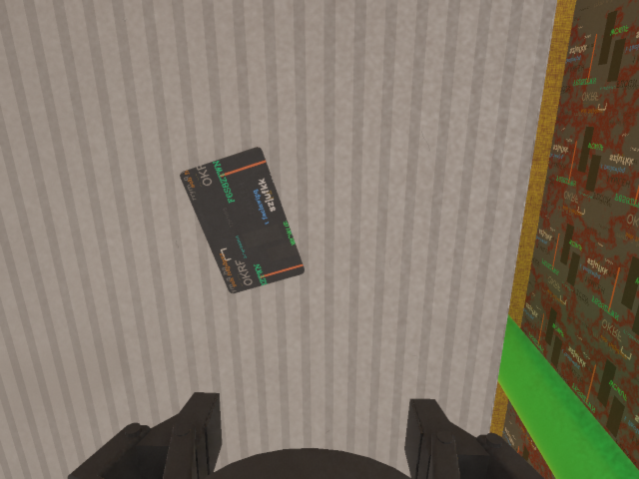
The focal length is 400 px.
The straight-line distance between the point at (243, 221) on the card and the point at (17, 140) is 14.4 centimeters.
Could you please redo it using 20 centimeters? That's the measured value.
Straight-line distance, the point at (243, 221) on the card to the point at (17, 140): 20 centimeters.
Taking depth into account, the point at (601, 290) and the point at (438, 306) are 79.9 centimeters apart.
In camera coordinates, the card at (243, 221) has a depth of 35.3 centimeters.
